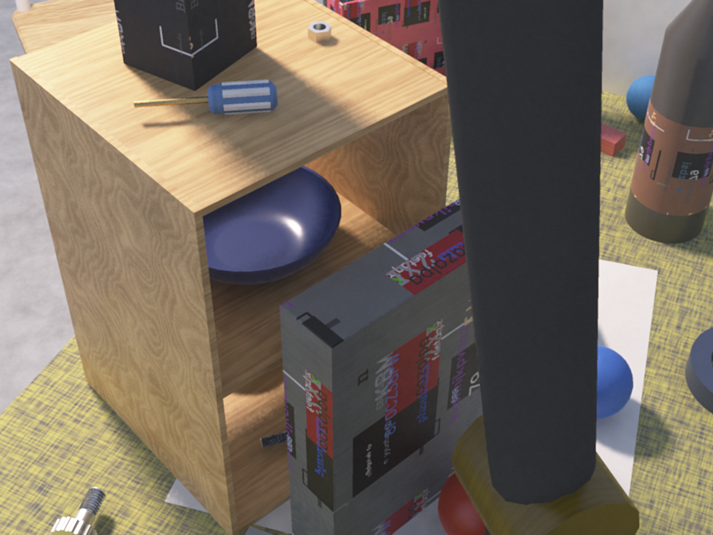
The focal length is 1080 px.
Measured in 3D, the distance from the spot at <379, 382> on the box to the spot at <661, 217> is 0.535 m.
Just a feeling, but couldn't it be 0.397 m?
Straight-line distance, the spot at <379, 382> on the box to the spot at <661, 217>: 0.535 m.
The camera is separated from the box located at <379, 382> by 0.757 m.
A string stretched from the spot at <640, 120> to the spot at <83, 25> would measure 1.316 m.
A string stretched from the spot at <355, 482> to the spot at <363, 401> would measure 0.087 m.
